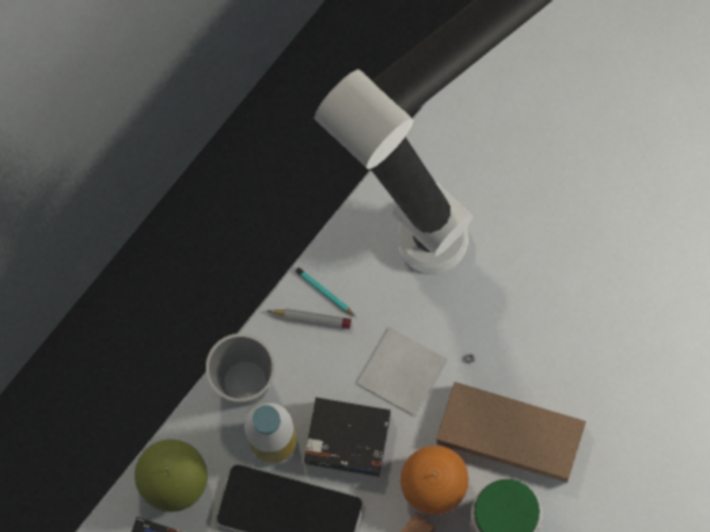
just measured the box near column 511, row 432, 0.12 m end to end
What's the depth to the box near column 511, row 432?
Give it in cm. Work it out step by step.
True size ≈ 12.0 cm (as stated)
Endpoints: (445, 412), (575, 451)
Apparent size = √((575 − 445)² + (451 − 412)²) = 136 px
Focal length ≈ 3050 px
Distance from the camera = focal length × true size ÷ apparent size = 3050 × 12.0 ÷ 136 = 269.1 cm
